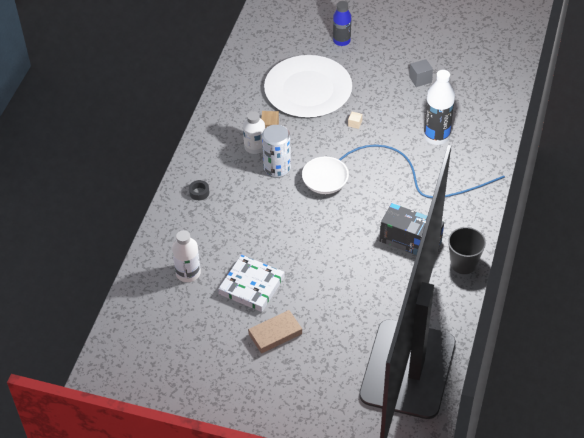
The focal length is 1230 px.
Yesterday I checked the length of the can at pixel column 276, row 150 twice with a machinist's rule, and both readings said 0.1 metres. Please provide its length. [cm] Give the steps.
Physical size = 10.0 cm (as stated)
There's nothing to calculate: the length is 10.0 cm.
